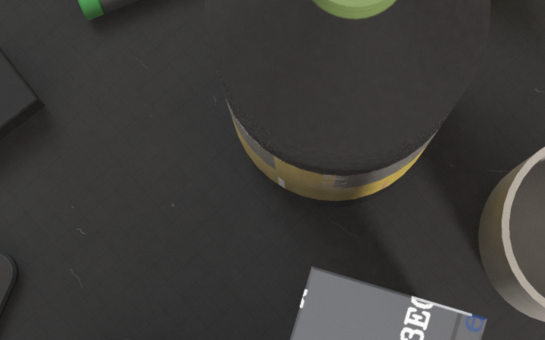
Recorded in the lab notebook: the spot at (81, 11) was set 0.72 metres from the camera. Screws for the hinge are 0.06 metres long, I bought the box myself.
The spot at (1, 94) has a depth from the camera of 0.7 metres.
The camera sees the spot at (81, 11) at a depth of 0.72 metres.
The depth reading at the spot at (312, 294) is 0.5 metres.
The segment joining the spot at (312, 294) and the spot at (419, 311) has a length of 0.03 metres.
